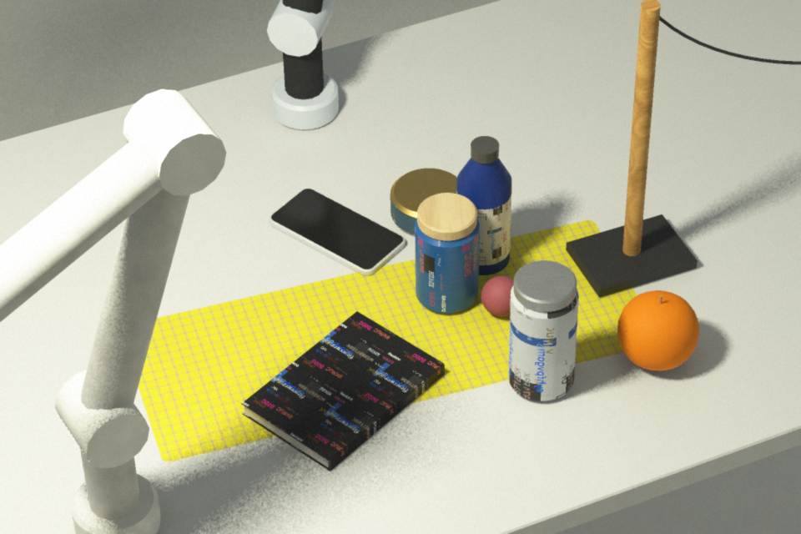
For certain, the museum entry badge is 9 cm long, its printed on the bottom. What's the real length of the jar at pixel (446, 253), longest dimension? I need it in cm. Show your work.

Depth ≈ 236.8 cm
Edges: (447, 193), (447, 312)
Apparent size = 312 − 193 = 119 px
Focal length ≈ 2250 px
Physical size = depth × apparent size ÷ focal length = 236.8 × 119 ÷ 2250 = 12.5 cm
